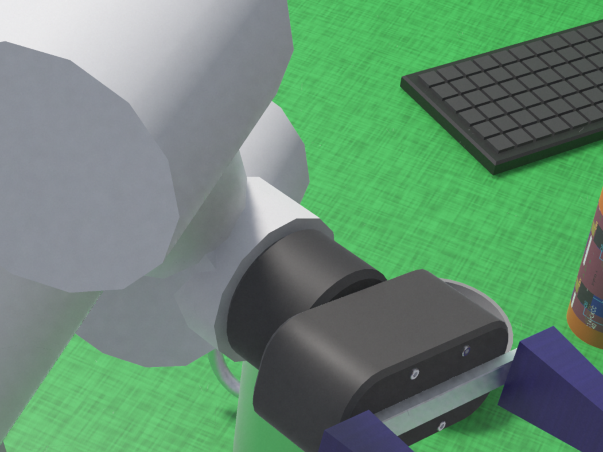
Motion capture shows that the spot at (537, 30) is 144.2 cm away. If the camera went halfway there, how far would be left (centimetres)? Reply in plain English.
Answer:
That would be 72.1 cm.
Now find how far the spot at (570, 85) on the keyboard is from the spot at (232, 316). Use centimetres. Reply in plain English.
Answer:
The segment joining the spot at (570, 85) on the keyboard and the spot at (232, 316) has a length of 71.6 cm.
